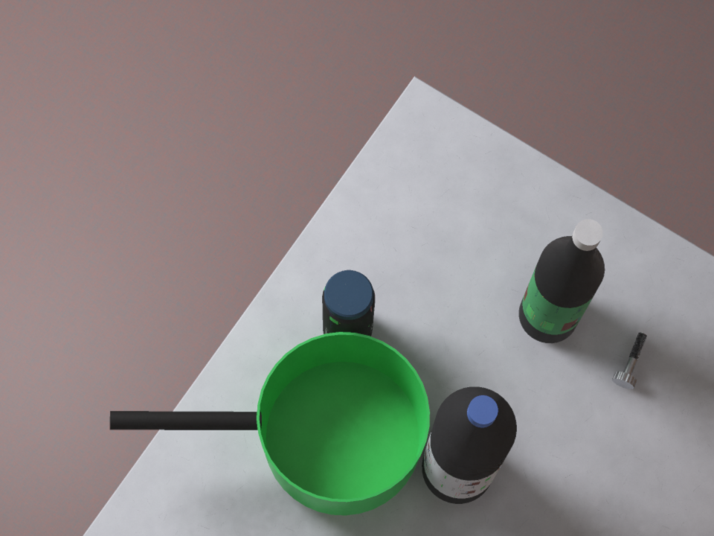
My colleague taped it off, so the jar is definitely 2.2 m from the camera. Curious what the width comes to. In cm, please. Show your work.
Distance: about 220.0 cm (given)
Edge pixels: (322, 301), (374, 303)
Apparent size = sqrt((374 - 322)^2 + (303 - 301)^2) = 52 px
Focal length: about 1430 px
Real size = distance * apparent size / focal length = 220.0 * 52 / 1430 = 8.0 cm
